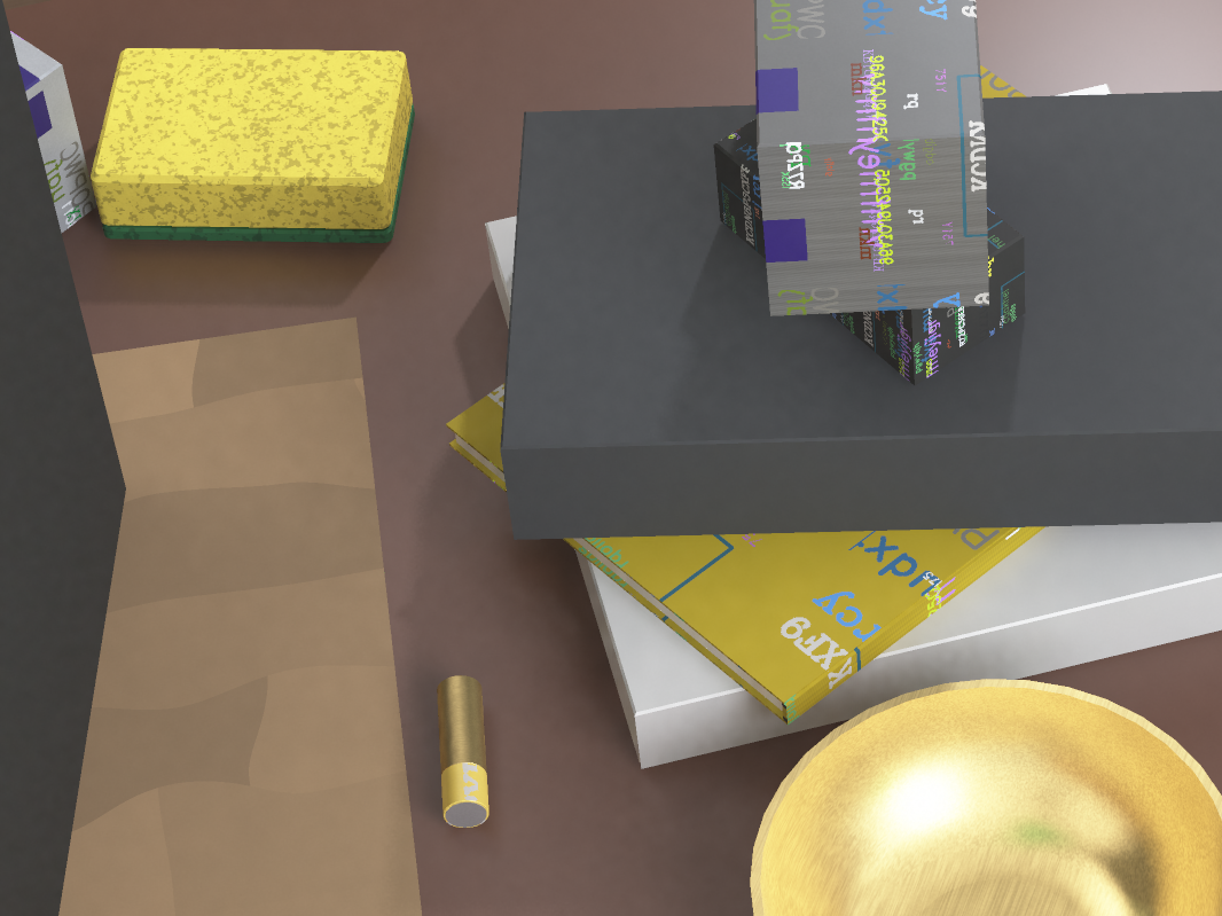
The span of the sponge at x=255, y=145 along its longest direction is 0.11 meters.
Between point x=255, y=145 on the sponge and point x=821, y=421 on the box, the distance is 0.28 meters.
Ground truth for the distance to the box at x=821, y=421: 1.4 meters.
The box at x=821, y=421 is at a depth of 1.4 meters.
